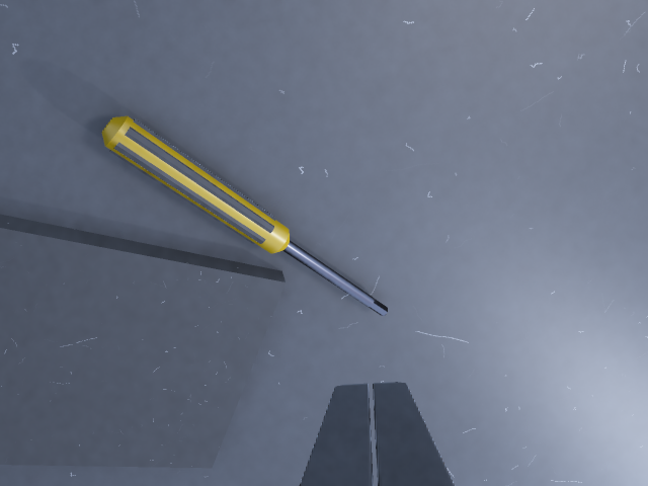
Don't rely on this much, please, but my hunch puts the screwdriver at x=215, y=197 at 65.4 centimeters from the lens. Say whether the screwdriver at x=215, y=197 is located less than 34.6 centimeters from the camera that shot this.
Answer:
yes
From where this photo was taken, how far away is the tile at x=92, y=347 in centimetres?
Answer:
19.4 centimeters
